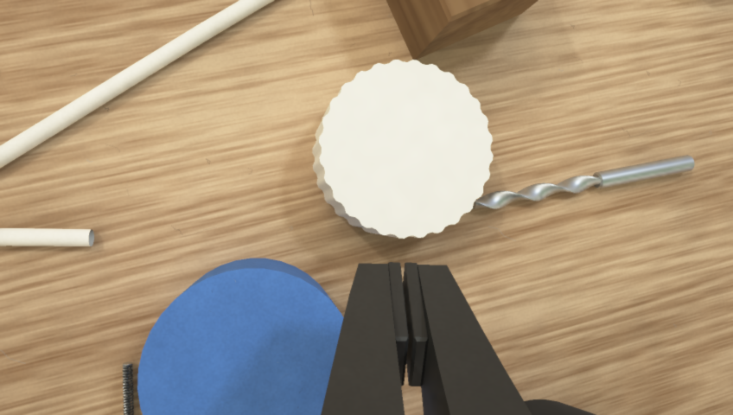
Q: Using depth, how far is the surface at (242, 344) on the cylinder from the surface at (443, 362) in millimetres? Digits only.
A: 70
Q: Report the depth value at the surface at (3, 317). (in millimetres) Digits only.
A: 152
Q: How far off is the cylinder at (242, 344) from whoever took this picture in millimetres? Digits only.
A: 132
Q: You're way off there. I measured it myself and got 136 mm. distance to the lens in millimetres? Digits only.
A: 136
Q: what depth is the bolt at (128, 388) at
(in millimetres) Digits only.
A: 159
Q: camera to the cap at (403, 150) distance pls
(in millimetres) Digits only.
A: 153
